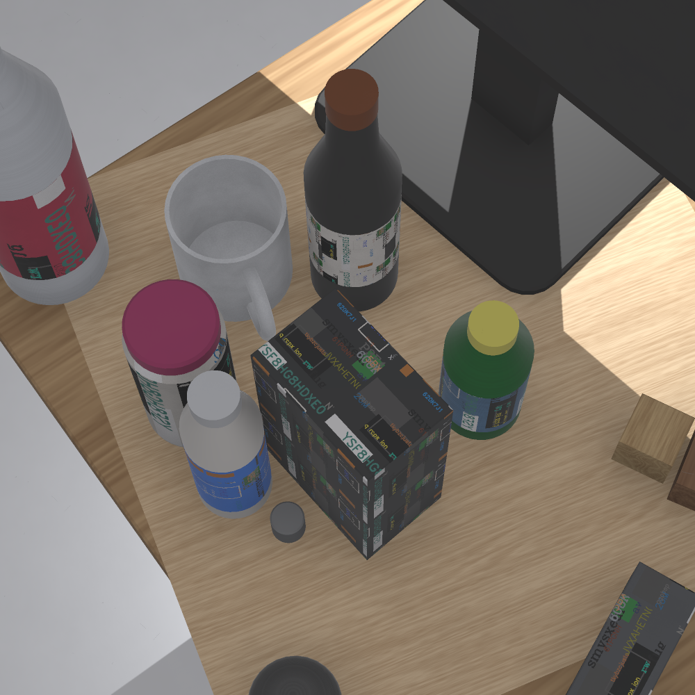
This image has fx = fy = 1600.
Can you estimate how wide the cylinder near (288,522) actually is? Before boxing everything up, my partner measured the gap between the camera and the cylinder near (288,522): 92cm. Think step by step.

Depth = 92.0 cm, as given
Edges: (271, 524), (304, 519)
Size in pixels = sqrt((304 - 271)**2 + (524 - 519)**2) = 33 px
True size = depth * size in pixels / focal length = 92.0 * 33 / 1600 = 1.9 cm
